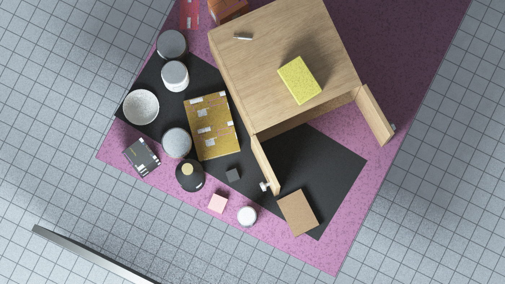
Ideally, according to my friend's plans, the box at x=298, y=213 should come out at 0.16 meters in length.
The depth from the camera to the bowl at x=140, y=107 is 4.27 meters.
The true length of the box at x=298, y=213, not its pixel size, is 0.11 meters.
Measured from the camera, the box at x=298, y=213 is 4.21 meters away.
